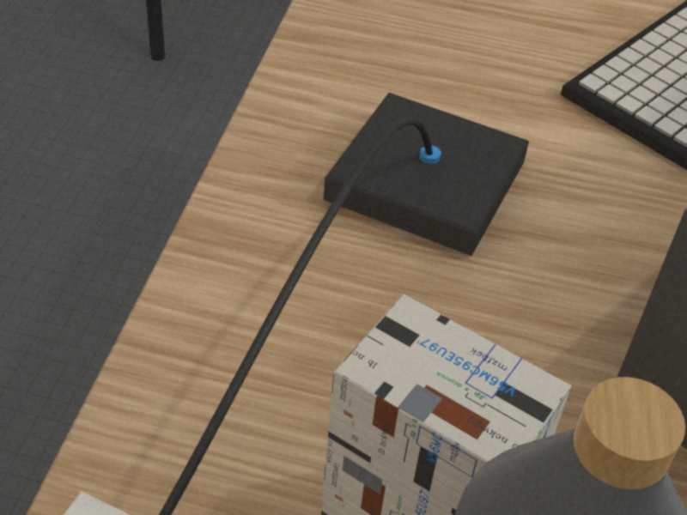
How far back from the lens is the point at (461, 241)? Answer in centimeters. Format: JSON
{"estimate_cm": 78.9}
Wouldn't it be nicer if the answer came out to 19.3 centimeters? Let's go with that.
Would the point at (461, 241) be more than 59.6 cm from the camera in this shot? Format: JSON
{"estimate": true}
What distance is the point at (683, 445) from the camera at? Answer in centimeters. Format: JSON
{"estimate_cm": 69.3}
